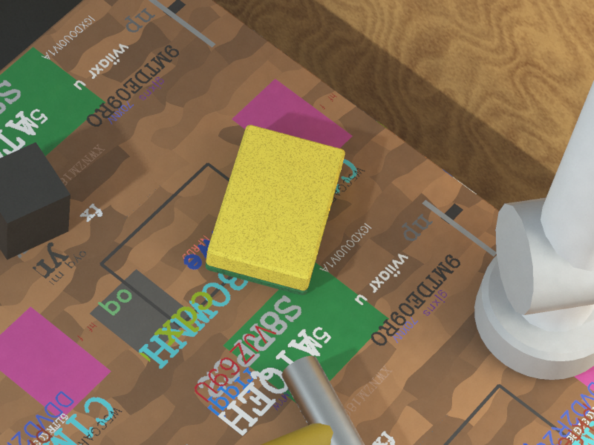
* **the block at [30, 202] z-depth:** 1.54 metres.
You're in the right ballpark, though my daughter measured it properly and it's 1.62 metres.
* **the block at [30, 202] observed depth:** 1.62 metres.
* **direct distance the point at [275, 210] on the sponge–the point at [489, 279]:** 0.17 metres.
